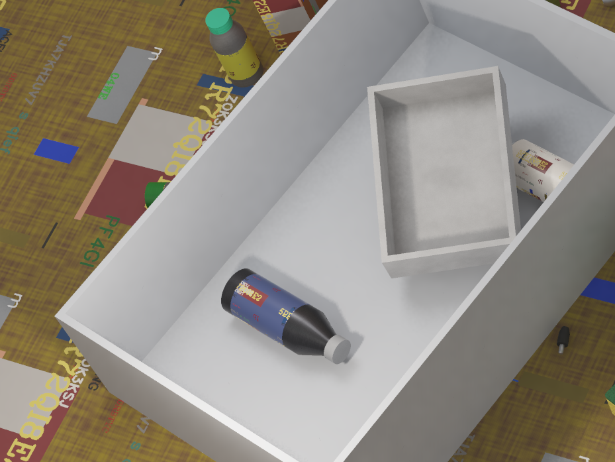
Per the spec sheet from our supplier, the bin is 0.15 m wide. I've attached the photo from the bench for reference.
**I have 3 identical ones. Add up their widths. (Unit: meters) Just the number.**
0.45

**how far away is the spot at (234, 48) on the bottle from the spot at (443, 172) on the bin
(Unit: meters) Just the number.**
0.32

